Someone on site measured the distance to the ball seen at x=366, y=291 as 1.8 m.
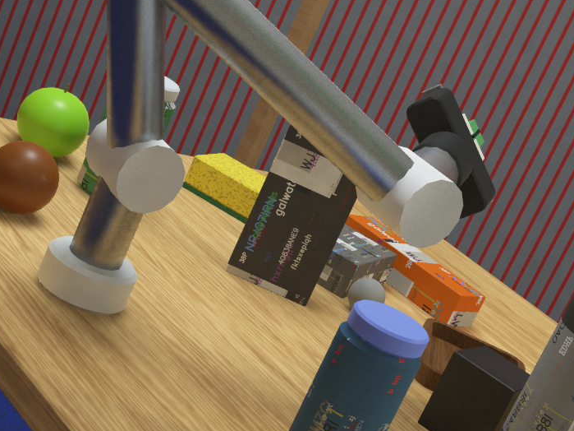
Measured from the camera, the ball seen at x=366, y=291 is 1.8 m away.
